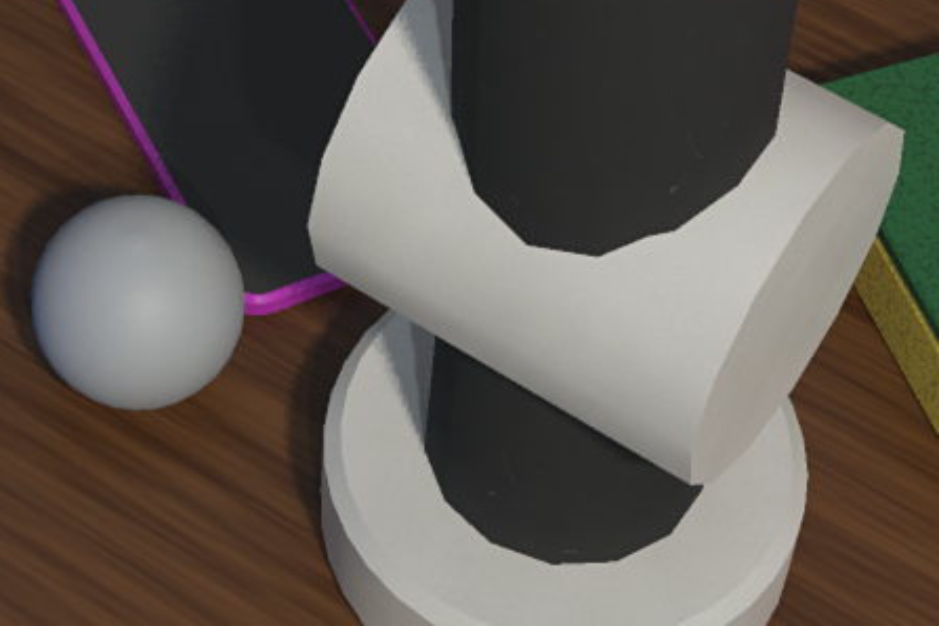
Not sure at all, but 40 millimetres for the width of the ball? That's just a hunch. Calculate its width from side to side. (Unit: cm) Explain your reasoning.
Distance ≈ 81.1 cm
Edge pixels: (32, 302), (242, 302)
Size in pixels = 242 − 32 = 210 px
Focal length ≈ 3280 px
Physical size = distance × size in pixels ÷ focal length = 81.1 × 210 ÷ 3280 = 5.2 cm
